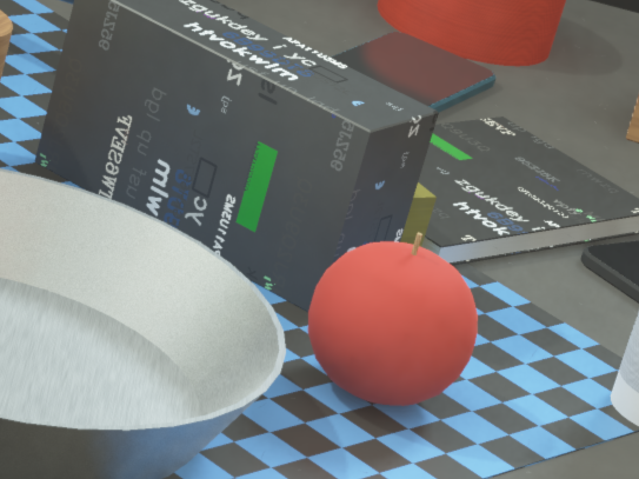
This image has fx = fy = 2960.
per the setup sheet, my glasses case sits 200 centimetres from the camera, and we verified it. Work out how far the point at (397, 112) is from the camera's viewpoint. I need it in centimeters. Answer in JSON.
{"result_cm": 140}
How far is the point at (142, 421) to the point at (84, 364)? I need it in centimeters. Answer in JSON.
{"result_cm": 5}
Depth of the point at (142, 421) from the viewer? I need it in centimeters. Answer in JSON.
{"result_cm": 125}
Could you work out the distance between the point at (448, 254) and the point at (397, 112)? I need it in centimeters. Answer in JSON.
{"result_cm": 13}
